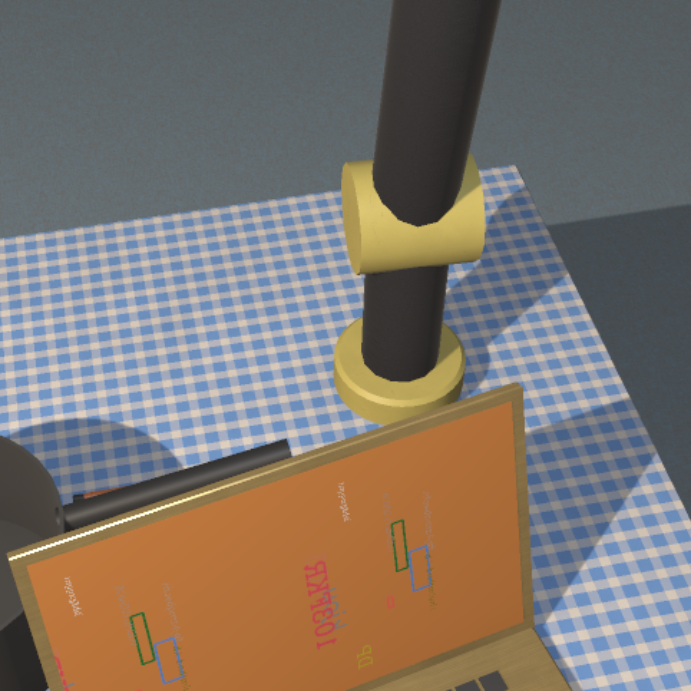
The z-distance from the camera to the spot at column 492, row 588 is 93.6 cm.
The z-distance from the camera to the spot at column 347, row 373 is 110.6 cm.
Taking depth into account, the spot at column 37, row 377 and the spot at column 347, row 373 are 27.8 cm apart.
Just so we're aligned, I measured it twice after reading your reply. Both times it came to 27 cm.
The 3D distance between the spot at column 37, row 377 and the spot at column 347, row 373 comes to 27 cm.
